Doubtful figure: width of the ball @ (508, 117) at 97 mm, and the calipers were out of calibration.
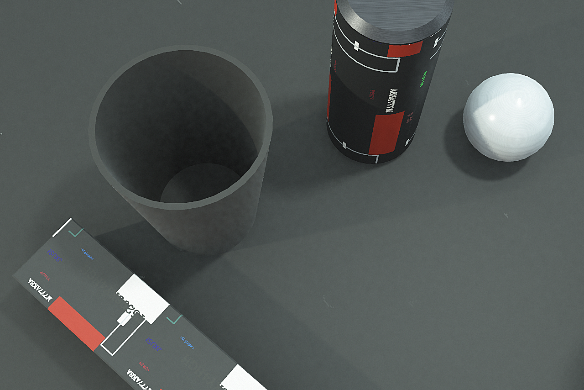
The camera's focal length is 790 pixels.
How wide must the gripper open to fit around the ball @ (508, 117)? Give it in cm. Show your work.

Depth ≈ 43.4 cm
Opposite edges: (463, 117), (554, 117)
Span in the image = 554 - 463 = 91 px
Physical span = depth × span in the image / focal length = 43.4 × 91 / 790 = 5.0 cm
